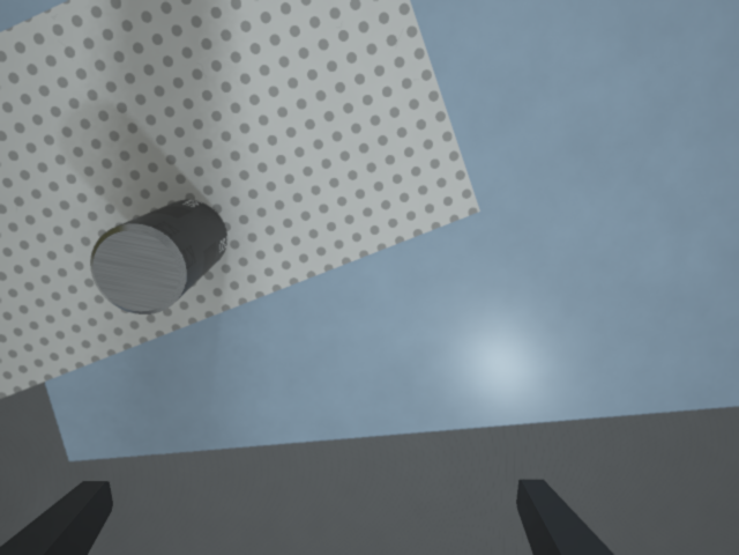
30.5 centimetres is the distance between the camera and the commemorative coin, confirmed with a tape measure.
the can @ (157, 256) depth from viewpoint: 33.9 centimetres
